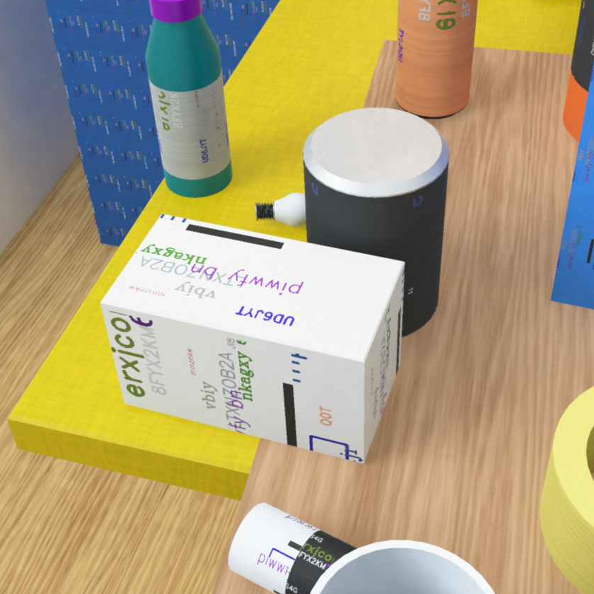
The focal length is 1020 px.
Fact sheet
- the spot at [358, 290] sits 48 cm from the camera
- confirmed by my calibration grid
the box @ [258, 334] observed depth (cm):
46
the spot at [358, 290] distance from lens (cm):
48
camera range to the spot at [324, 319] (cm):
47
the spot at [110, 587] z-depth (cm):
142
